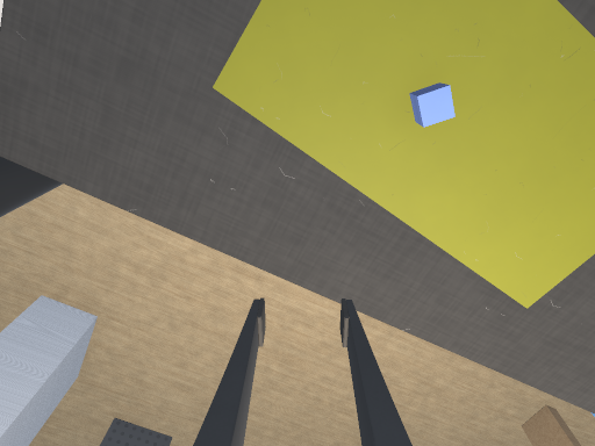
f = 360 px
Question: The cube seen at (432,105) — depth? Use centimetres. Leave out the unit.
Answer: 34.8

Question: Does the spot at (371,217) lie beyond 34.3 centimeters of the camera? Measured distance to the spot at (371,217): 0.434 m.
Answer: yes

